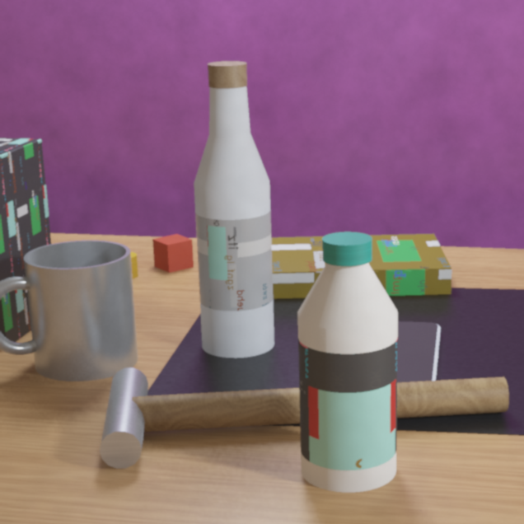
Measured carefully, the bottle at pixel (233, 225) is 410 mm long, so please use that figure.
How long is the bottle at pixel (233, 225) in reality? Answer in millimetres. 410
